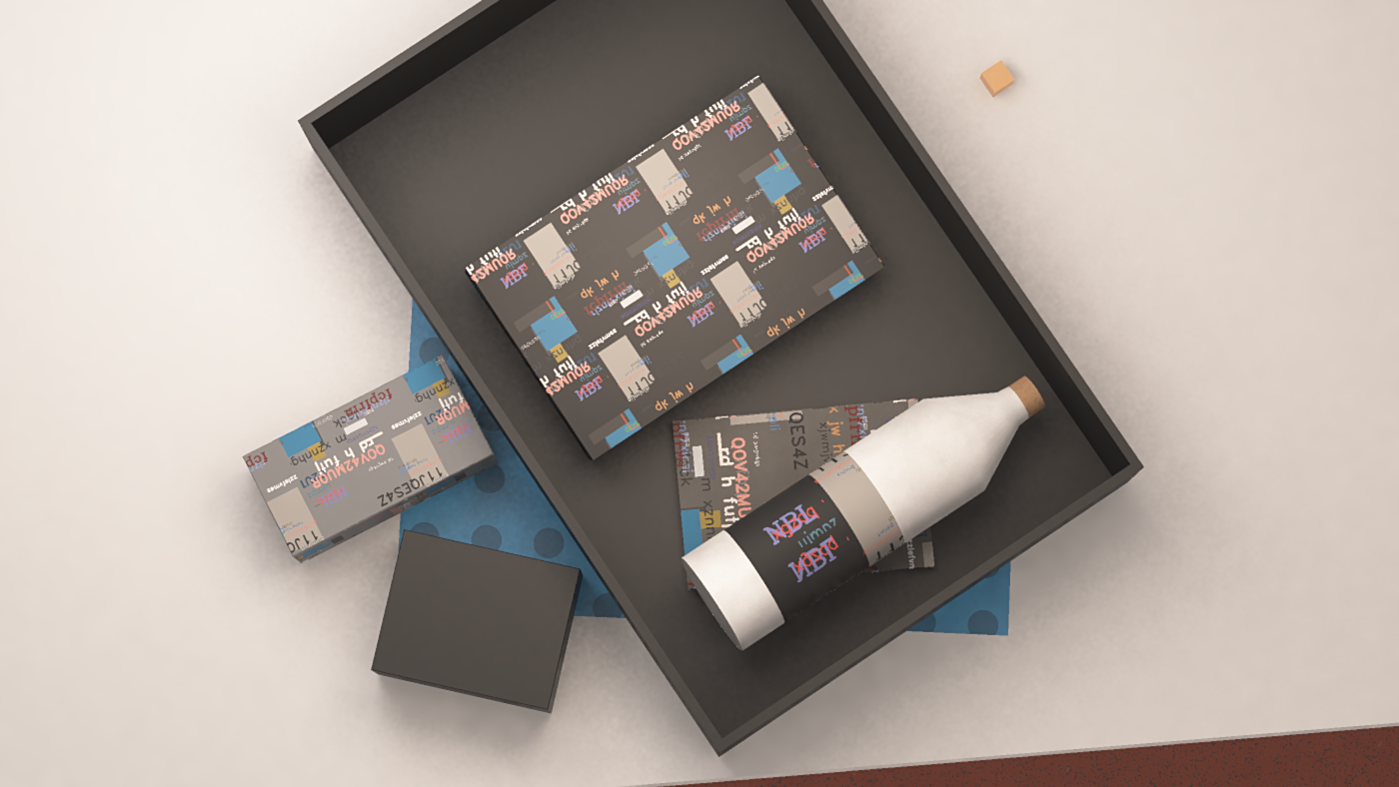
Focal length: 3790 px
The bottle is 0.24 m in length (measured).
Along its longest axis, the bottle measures 0.24 m.
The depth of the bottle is 2.25 m.
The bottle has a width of 0.06 m.
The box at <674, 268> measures 0.14 m across.
